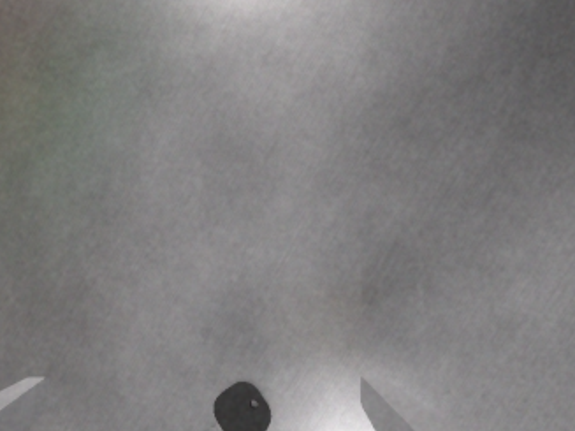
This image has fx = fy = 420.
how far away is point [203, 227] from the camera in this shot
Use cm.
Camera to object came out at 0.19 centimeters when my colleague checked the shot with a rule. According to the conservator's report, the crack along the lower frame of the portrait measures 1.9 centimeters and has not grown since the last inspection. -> 0.19 centimeters can't be right. It looks like about 21.9 centimeters.
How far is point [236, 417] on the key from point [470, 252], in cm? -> 13.3 centimeters.
